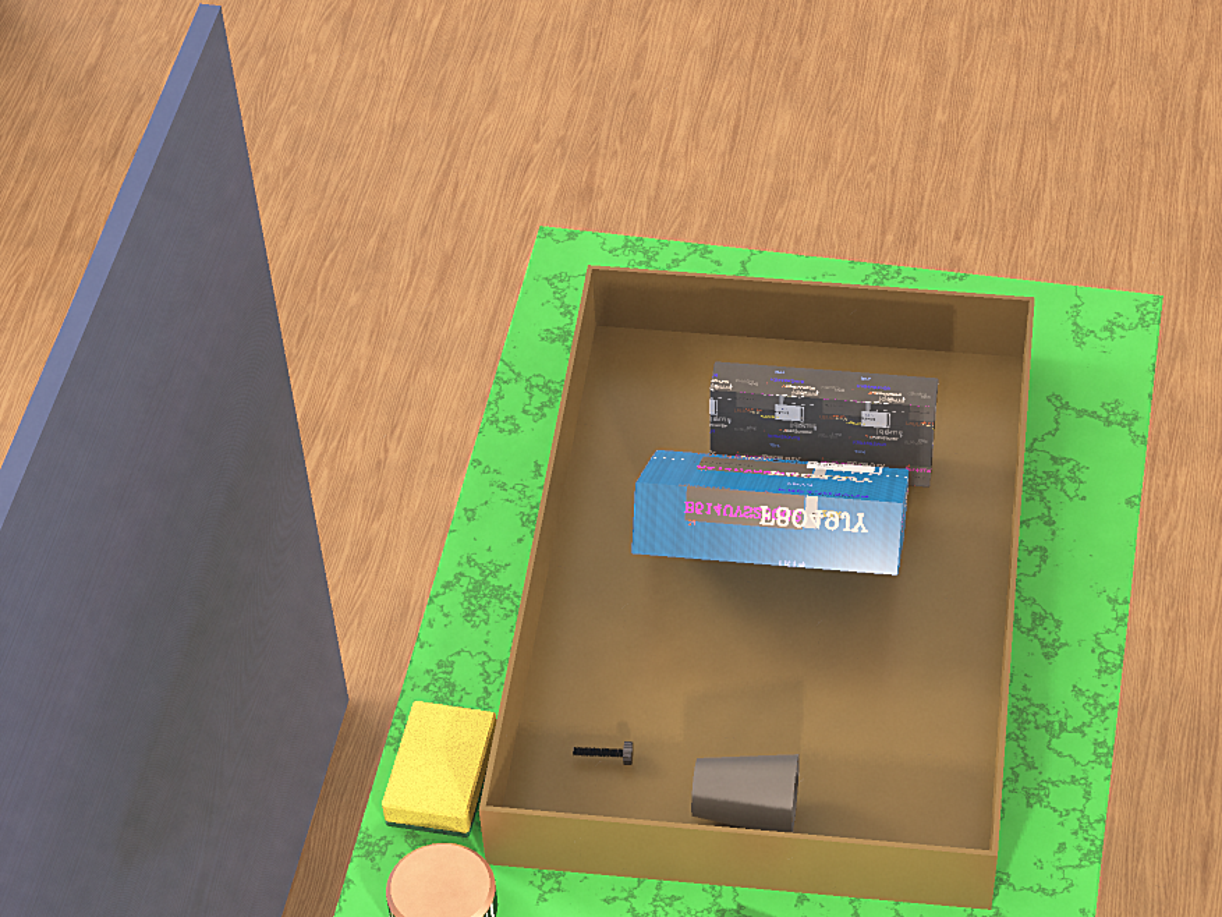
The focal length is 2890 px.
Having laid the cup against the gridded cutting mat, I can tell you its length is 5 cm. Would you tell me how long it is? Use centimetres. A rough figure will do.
5 cm

